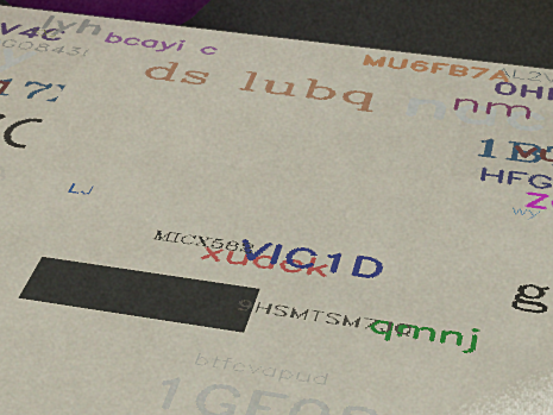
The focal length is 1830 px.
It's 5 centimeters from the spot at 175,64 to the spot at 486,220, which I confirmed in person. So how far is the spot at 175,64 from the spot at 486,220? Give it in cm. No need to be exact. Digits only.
5

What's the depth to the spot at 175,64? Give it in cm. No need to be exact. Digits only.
23

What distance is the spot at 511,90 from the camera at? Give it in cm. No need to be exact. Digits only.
23

